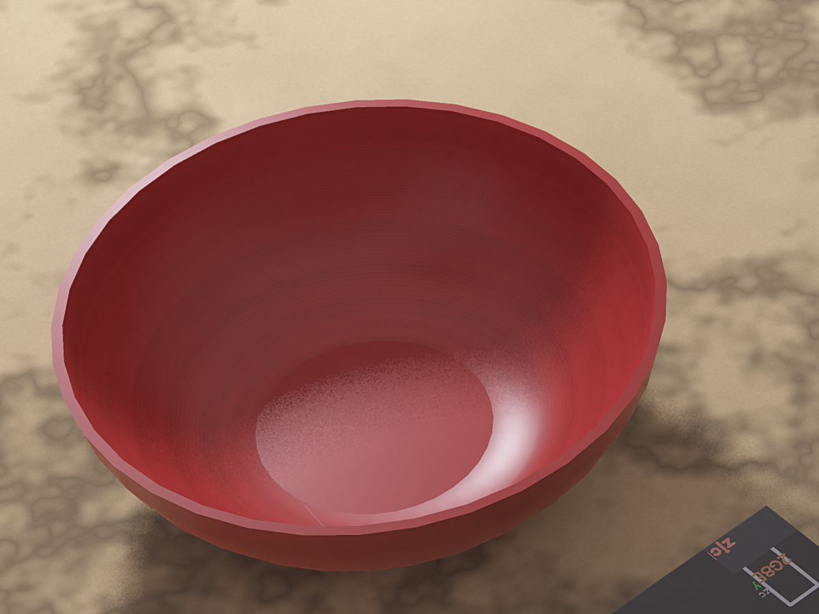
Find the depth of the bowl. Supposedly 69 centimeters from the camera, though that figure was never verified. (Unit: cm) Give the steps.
True span ≈ 16.2 cm
Endpoints: (51, 334), (661, 334)
Span in the image = 661 − 51 = 610 px
Focal length ≈ 3510 px
Depth = focal length × true span / span in the image = 3510 × 16.2 / 610 = 93.2 cm
